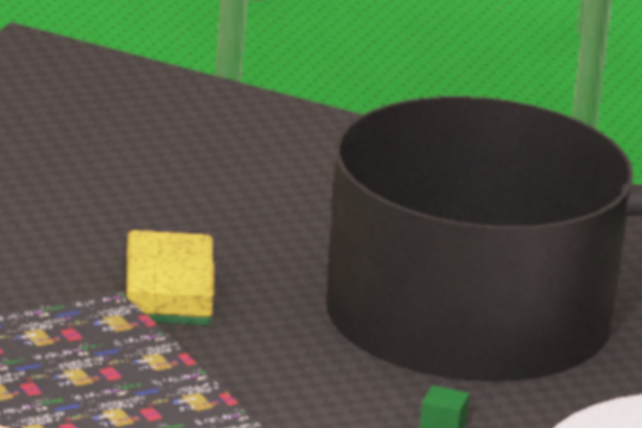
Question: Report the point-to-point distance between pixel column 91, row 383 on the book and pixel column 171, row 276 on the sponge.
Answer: 0.16m.

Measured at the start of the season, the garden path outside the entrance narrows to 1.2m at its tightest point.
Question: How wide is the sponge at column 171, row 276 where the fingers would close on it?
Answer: 0.05m.

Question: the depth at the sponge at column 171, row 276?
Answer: 3.17m.

